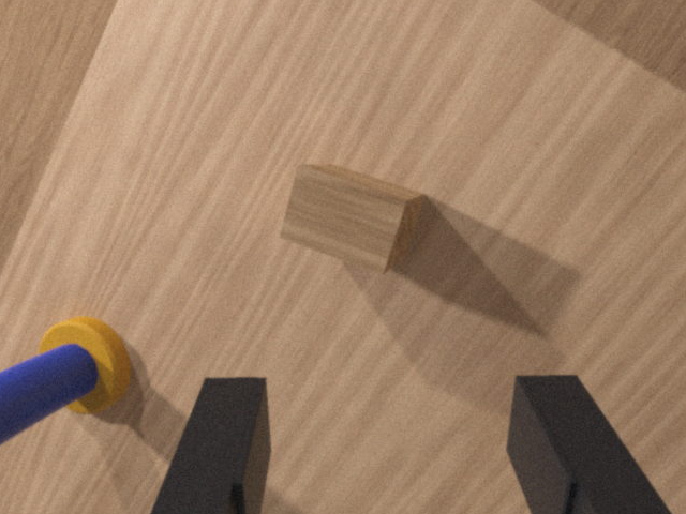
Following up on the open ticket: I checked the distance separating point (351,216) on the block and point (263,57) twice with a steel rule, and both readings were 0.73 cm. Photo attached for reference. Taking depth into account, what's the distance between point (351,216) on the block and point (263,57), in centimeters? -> About 16.2 cm, going by the photo. Is 0.73 cm a typo?
